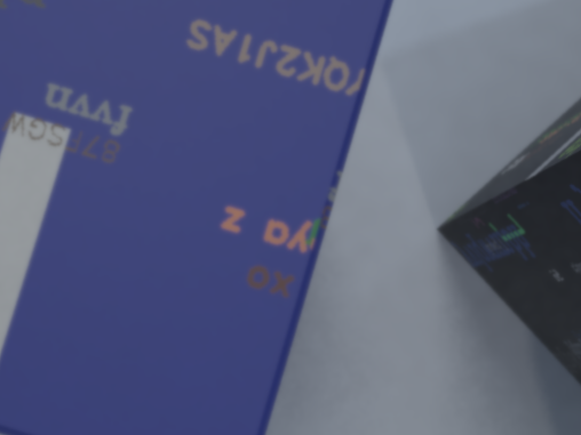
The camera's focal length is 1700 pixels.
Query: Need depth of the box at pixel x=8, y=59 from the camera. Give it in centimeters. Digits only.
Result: 15.3
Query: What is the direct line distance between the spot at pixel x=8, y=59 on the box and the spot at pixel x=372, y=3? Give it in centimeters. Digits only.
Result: 3.4
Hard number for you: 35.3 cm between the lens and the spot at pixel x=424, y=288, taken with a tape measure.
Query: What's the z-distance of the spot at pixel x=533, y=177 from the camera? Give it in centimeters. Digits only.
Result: 26.5
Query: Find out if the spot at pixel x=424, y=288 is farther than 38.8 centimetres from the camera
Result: no
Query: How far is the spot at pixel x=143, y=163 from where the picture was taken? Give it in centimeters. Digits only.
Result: 15.3
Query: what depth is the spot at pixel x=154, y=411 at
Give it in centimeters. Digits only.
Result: 15.1
